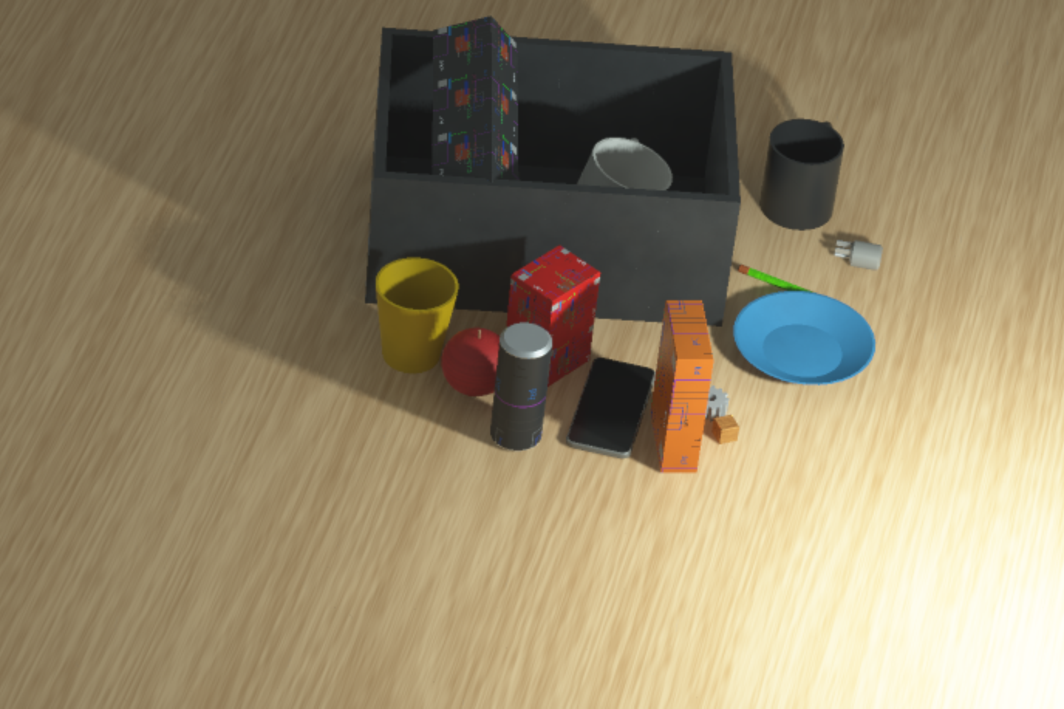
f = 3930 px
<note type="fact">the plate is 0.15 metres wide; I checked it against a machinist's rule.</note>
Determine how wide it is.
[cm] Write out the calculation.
Real span = 15.0 cm, as given
There's nothing to calculate: the width is 15.0 cm.
